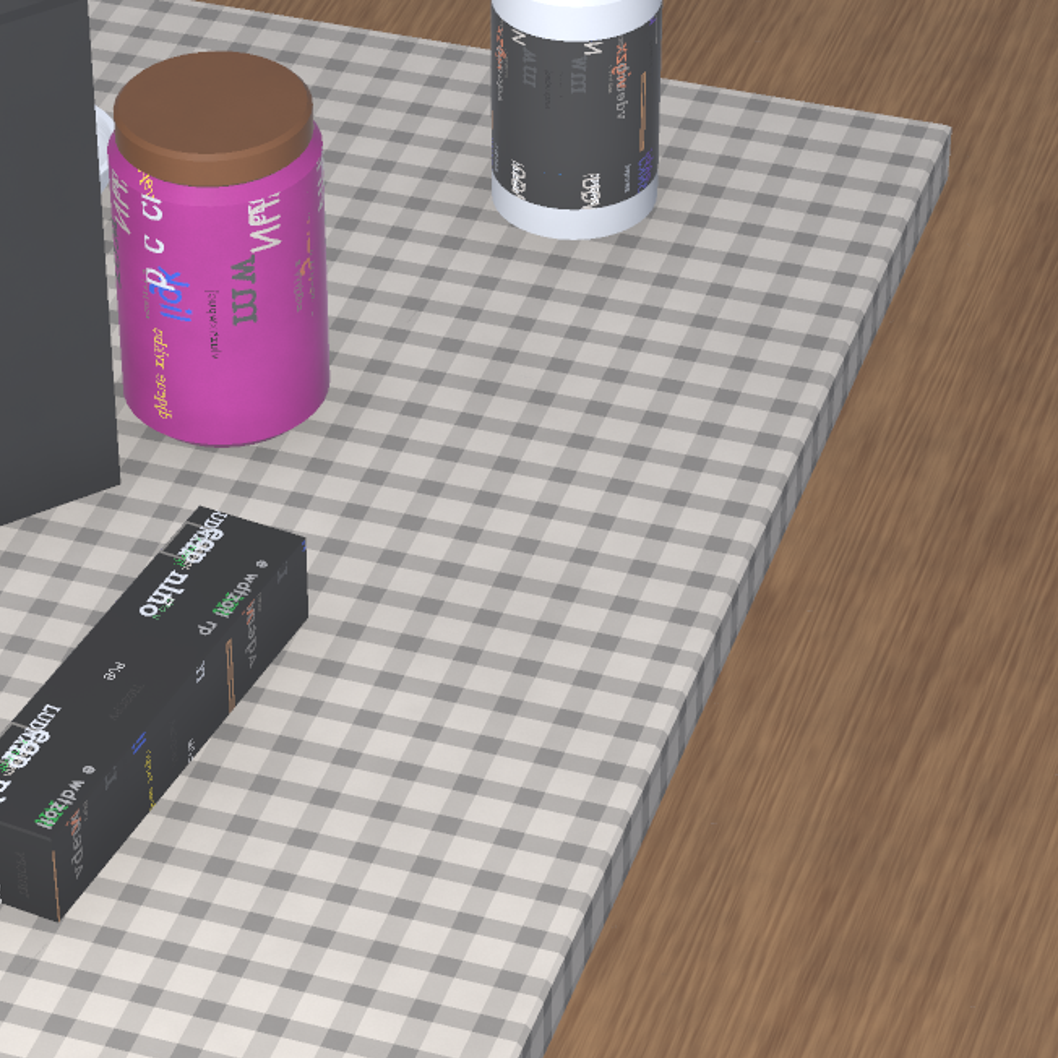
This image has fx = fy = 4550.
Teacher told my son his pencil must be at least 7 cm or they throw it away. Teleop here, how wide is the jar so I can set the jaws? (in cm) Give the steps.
Distance from the camera ≈ 175.3 cm
Edges: (114, 254), (324, 244)
Apparent size = √((324 − 114)² + (254 − 244)²) = 210 px
Real size = distance from the camera × apparent size ÷ focal length = 175.3 × 210 ÷ 4550 = 8.1 cm
